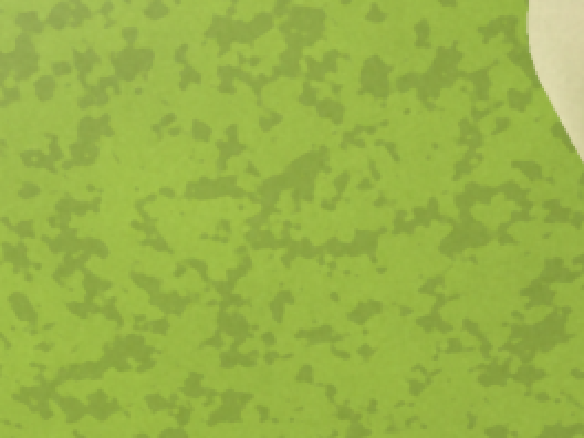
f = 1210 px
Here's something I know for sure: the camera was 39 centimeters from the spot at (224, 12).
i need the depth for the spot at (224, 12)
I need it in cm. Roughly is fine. 39
